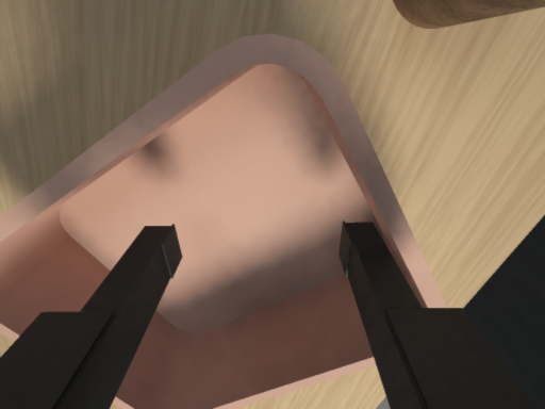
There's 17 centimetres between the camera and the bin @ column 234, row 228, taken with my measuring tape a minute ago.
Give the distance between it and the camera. The camera depth at the bin @ column 234, row 228 is 17 centimetres.
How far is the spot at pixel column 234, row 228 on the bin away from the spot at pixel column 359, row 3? Taking depth into account, the spot at pixel column 234, row 228 on the bin and the spot at pixel column 359, row 3 are 13 centimetres apart.
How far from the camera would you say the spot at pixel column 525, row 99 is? The distance from the camera to the spot at pixel column 525, row 99 is 13.3 centimetres.
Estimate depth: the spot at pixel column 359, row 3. Along the camera's viewing axis, the spot at pixel column 359, row 3 is 11.7 centimetres out.
